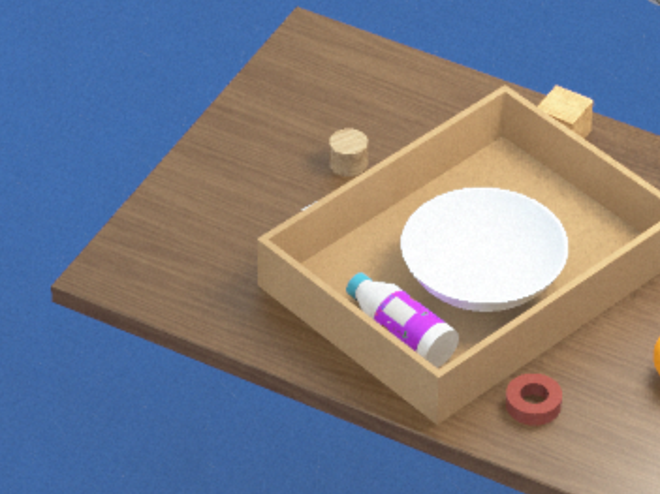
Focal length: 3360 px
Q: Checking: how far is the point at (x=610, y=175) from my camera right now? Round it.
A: approx. 13 ft
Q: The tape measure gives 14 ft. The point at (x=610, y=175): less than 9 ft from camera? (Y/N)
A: N
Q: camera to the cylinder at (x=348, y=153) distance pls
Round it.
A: approx. 14 ft
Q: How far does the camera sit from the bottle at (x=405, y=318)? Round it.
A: approx. 13 ft
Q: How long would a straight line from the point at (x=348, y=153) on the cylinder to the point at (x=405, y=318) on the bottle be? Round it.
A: approx. 1 ft
